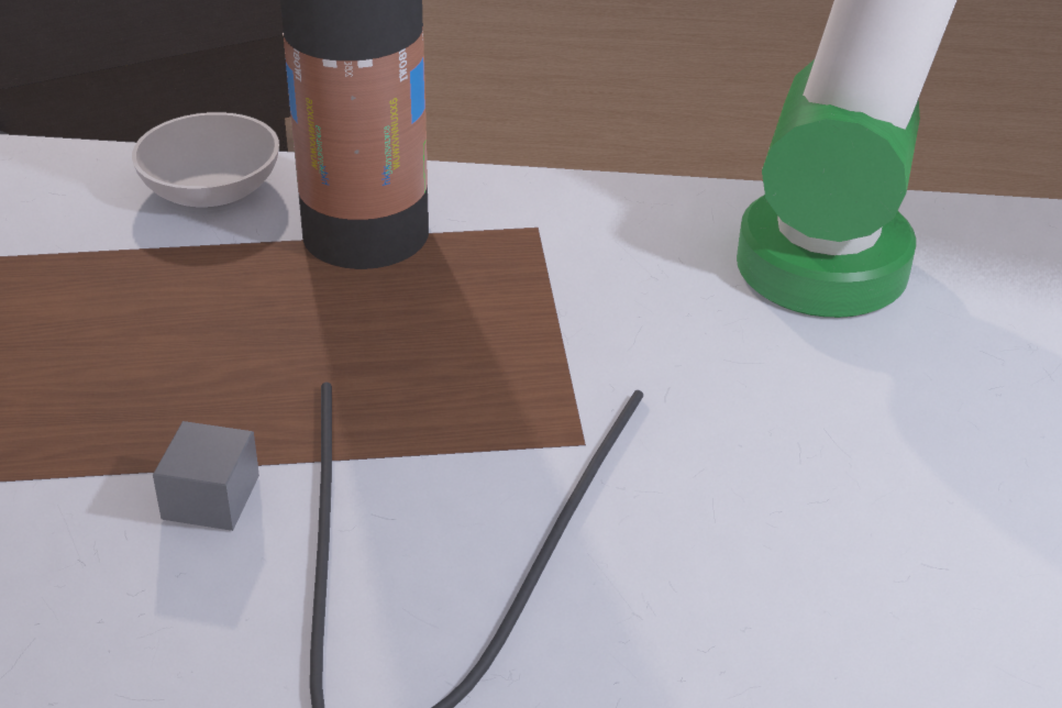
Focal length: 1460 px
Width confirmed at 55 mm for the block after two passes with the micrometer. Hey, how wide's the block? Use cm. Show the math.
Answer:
Real span ~ 5.5 cm (given)
So the width is 5.5 cm.
